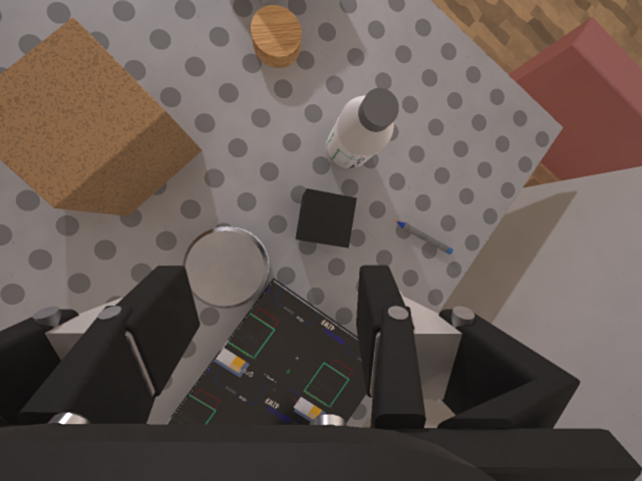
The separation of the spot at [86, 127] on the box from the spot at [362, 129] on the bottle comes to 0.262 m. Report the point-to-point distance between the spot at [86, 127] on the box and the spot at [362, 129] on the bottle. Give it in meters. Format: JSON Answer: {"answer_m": 0.262}
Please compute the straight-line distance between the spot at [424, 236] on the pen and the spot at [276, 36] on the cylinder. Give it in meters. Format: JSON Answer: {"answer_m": 0.355}
